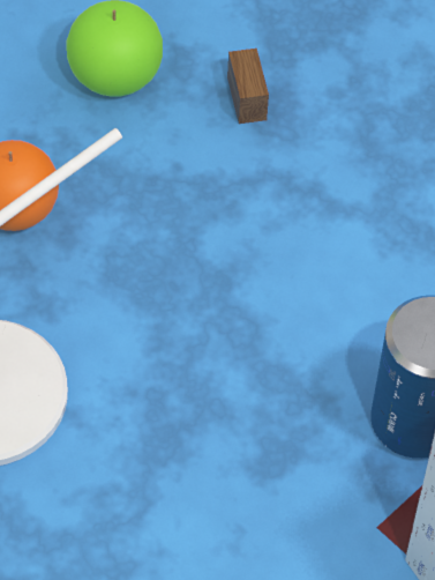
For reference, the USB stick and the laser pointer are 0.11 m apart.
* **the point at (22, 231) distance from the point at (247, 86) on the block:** 0.21 m
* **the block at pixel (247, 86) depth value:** 1.65 m
